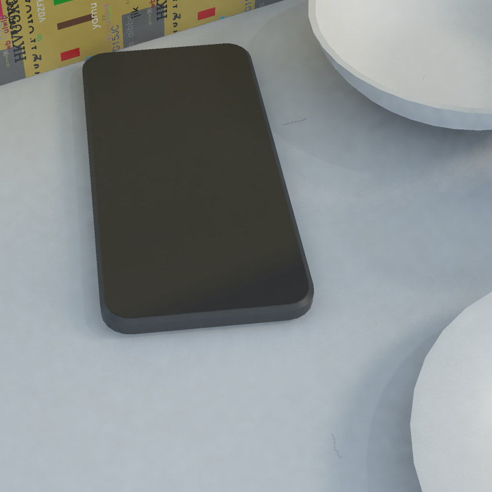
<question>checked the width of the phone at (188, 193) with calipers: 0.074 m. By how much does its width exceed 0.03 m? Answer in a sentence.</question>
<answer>That comes to 0.044 m.</answer>
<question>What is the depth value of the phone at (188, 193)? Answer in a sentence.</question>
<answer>It's 0.374 m away.</answer>
